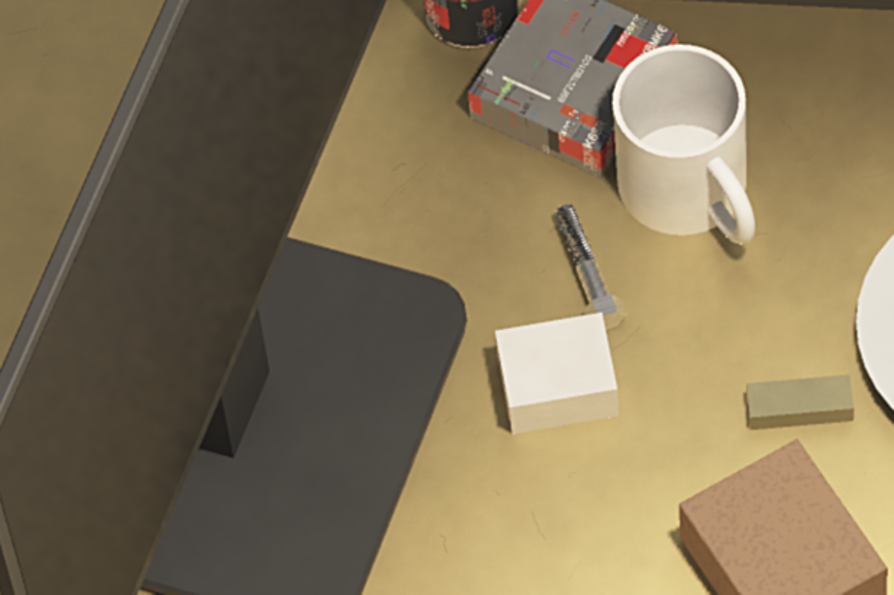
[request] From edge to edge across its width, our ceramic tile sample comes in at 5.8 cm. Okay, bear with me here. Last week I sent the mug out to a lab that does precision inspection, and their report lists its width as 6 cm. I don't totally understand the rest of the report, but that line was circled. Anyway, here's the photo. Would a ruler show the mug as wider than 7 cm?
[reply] no
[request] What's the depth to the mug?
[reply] 248 cm.
